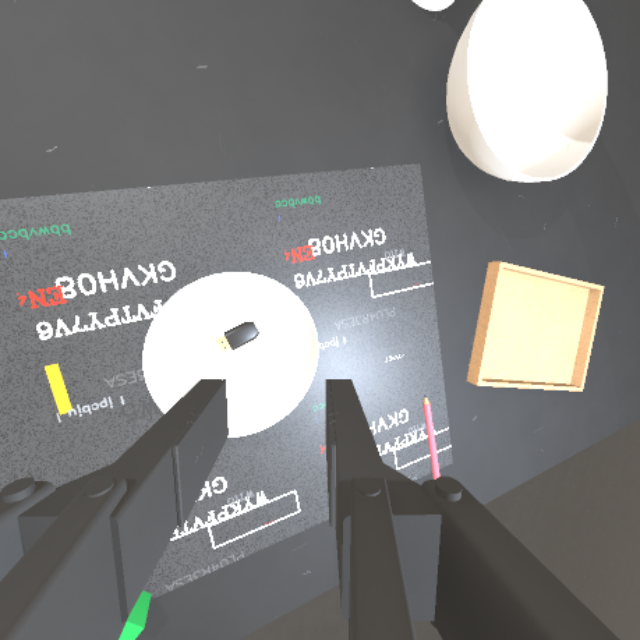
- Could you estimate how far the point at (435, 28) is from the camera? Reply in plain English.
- That's 31 centimetres.
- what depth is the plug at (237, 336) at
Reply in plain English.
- 29 centimetres.
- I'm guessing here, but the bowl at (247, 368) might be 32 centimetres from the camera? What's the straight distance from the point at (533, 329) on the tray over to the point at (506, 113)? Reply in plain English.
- About 29 centimetres.
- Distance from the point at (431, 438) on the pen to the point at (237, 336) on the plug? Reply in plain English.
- Somewhere around 27 centimetres.
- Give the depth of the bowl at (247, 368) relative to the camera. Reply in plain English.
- Its depth is about 30 centimetres.
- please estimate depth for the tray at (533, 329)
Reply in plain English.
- About 43 centimetres from the camera.
